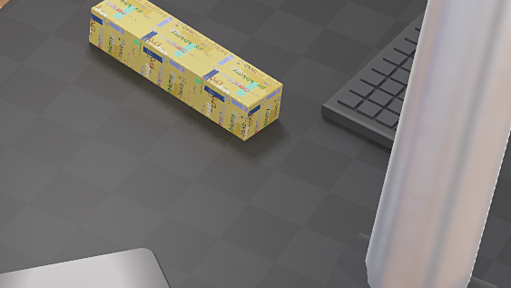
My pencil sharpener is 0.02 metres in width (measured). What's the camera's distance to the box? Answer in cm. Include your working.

True span ≈ 5.7 cm
Edges: (167, 90), (202, 34)
Apparent span = √((202 - 167)² + (90 - 34)²) = 66 px
Focal length ≈ 2140 px
Depth = focal length × true span / apparent span = 2140 × 5.7 / 66 = 184.8 cm
